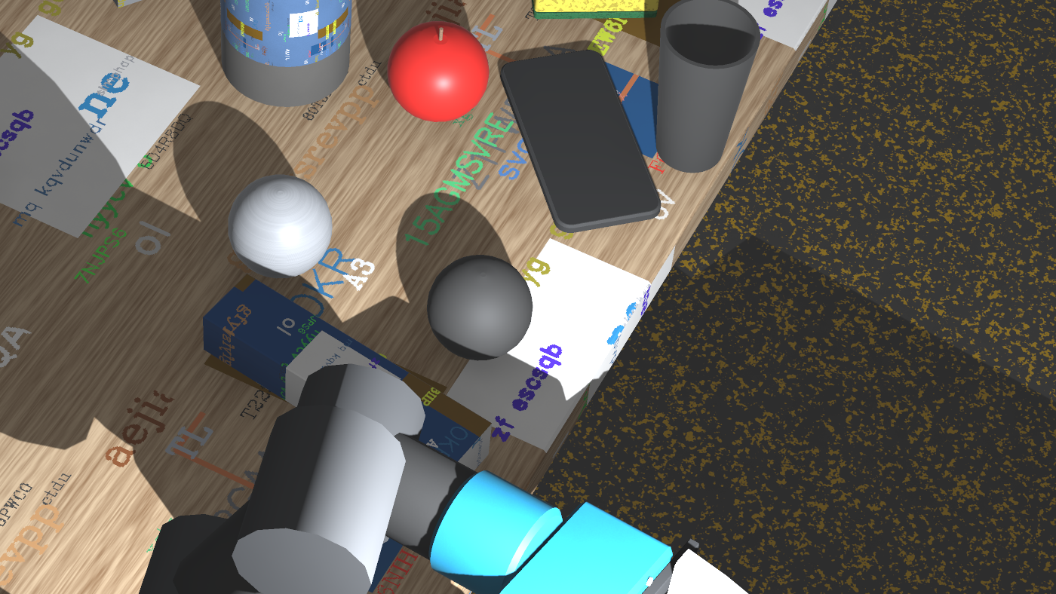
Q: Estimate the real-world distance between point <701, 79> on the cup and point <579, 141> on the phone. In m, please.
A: around 0.12 meters
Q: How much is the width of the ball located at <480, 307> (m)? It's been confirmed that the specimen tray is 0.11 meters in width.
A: around 0.07 meters
